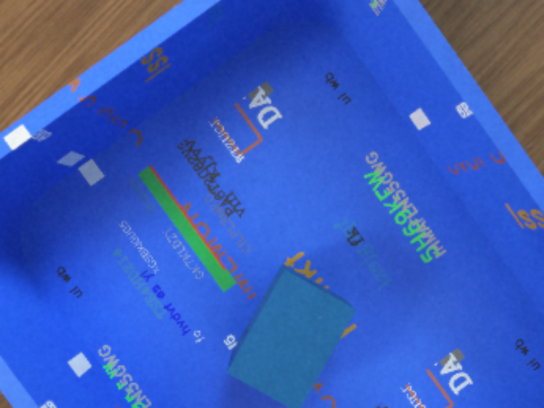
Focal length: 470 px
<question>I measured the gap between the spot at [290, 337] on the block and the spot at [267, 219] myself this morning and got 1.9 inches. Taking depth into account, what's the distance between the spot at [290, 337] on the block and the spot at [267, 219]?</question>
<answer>1.9 inches</answer>
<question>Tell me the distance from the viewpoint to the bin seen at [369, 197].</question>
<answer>roughly 7.4 inches</answer>
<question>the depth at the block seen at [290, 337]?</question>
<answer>roughly 6.3 inches</answer>
